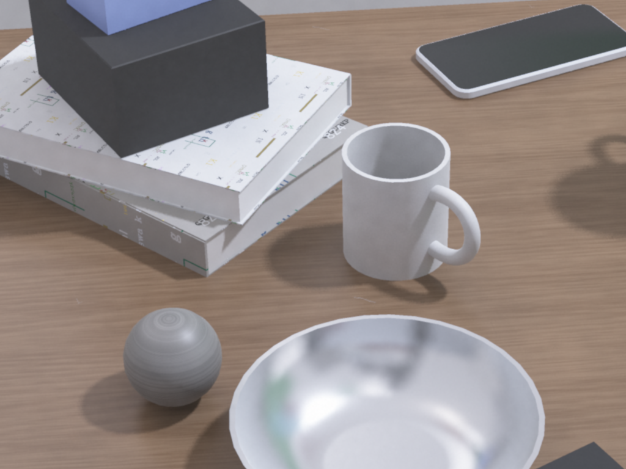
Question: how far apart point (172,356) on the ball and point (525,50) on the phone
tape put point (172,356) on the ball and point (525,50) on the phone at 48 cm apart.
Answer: 48 cm

